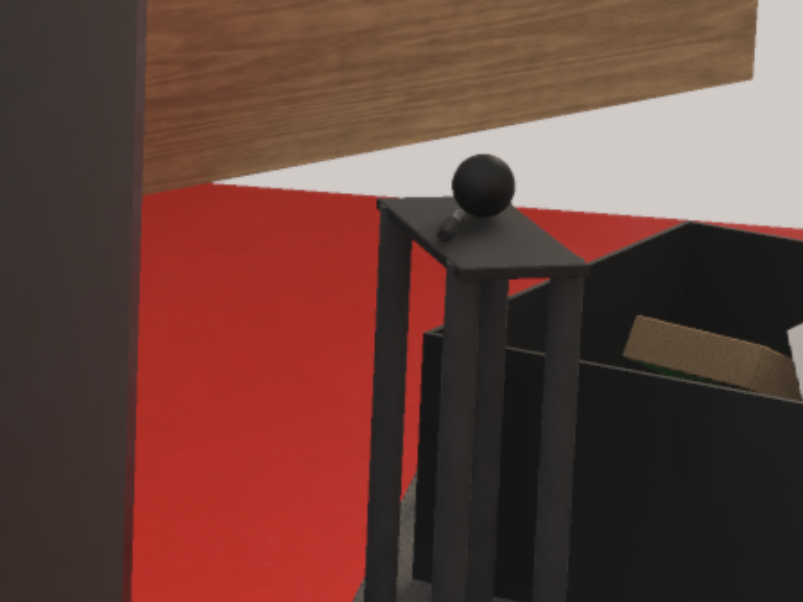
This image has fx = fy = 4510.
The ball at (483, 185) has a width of 0.04 m.
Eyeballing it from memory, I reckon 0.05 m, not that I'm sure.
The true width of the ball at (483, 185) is 0.04 m.
